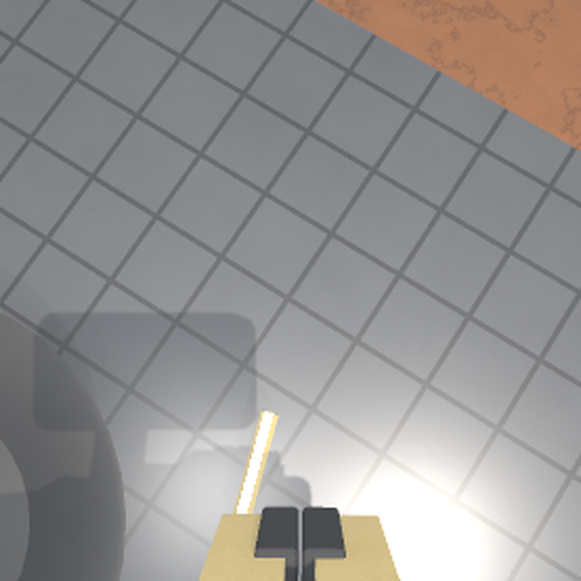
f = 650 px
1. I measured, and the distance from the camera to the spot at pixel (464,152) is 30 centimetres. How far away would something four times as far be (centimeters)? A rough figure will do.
120
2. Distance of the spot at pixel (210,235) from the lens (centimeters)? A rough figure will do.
29
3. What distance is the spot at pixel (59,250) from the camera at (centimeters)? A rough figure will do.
29
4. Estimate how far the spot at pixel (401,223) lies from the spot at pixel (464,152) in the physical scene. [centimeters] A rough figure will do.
4
